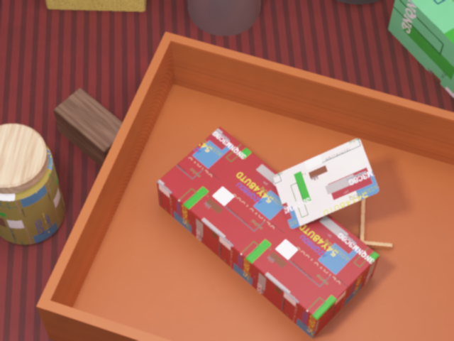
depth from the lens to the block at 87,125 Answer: 37.3 inches
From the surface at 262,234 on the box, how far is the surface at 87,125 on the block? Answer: 7.9 inches
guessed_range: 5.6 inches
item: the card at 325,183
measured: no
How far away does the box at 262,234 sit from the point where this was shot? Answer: 34.7 inches
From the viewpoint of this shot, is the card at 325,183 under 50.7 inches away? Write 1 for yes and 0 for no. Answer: 1
